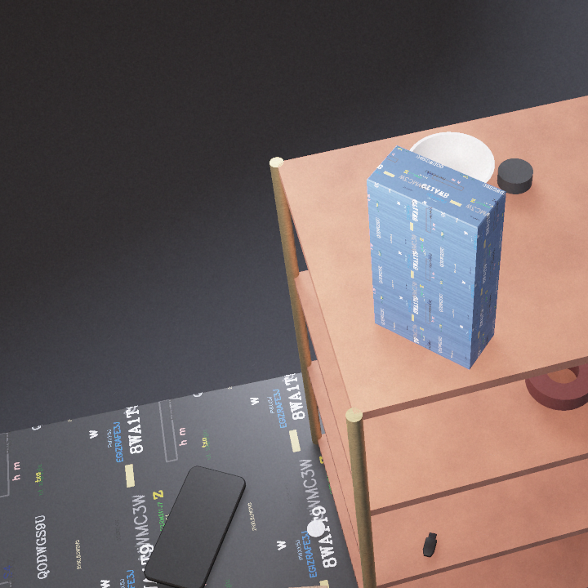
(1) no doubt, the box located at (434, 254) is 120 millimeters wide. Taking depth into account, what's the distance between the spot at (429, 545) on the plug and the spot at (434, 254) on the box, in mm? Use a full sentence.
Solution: The straight-line distance between the spot at (429, 545) on the plug and the spot at (434, 254) on the box is 546 millimeters.
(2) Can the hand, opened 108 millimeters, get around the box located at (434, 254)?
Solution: no
